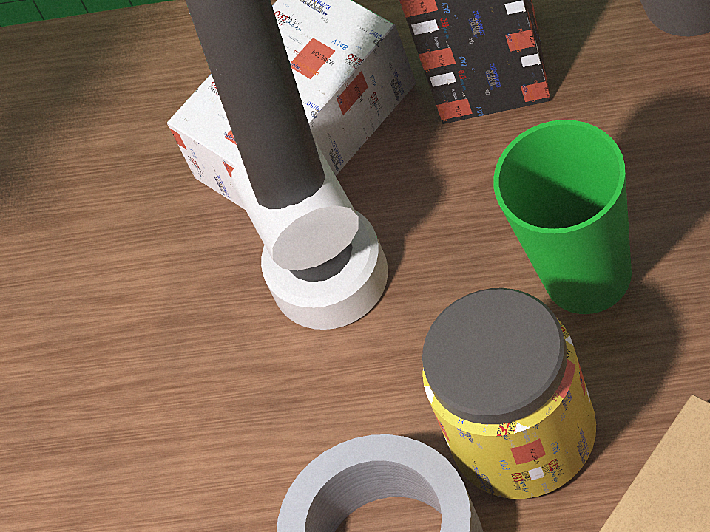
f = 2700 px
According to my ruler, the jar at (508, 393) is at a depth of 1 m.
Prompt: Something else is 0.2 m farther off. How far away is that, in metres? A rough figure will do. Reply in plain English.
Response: That would be 1.2 m.

